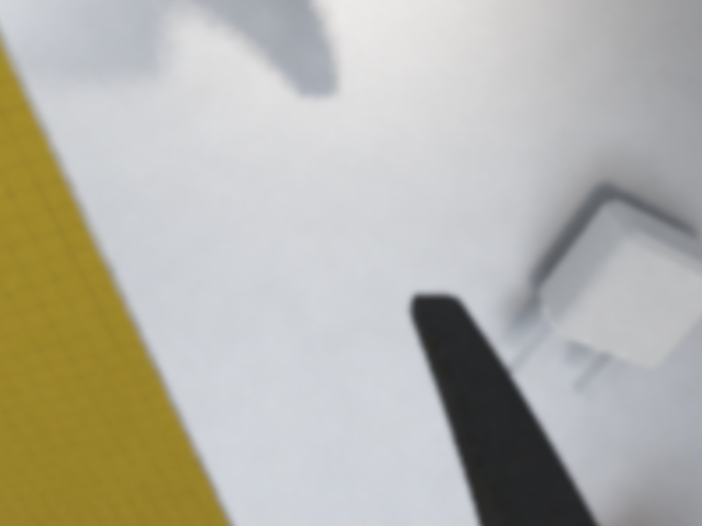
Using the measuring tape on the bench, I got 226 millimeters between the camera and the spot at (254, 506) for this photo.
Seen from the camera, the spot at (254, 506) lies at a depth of 226 millimeters.
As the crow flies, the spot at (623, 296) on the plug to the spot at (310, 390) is 75 millimeters.
